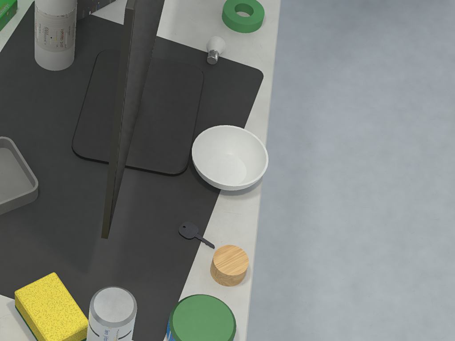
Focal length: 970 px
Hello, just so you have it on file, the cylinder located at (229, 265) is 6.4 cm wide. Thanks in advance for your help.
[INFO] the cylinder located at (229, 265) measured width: 6.4 cm
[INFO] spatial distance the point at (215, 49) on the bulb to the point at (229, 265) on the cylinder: 55.6 cm
